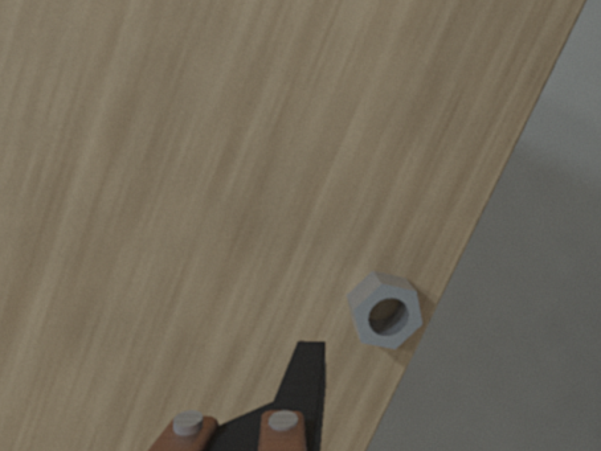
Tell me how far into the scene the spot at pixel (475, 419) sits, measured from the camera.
Around 117.9 cm
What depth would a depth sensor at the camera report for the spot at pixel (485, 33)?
Around 13.9 cm
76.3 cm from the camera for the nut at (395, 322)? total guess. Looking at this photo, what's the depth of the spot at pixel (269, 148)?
Around 14.1 cm
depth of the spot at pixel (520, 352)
Around 114 cm
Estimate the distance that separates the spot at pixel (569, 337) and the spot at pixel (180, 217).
Around 122.2 cm
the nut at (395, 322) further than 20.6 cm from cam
No
